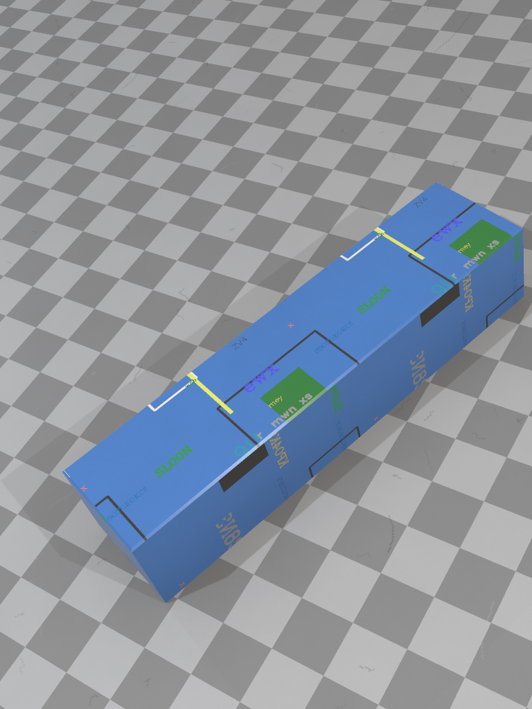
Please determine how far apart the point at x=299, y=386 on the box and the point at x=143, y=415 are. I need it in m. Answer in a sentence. From the point at x=299, y=386 on the box to the point at x=143, y=415 it is 0.056 m.
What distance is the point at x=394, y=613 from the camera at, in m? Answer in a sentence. The camera sees the point at x=394, y=613 at a depth of 0.312 m.
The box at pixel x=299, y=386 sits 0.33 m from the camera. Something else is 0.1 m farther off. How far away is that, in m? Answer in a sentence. That comes to 0.43 m.
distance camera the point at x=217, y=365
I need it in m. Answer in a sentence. The point at x=217, y=365 sits 0.344 m from the camera.
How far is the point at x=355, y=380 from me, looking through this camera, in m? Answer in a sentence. In camera coordinates, the point at x=355, y=380 has a depth of 0.336 m.
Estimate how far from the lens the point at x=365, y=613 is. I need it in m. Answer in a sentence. The camera sees the point at x=365, y=613 at a depth of 0.314 m.
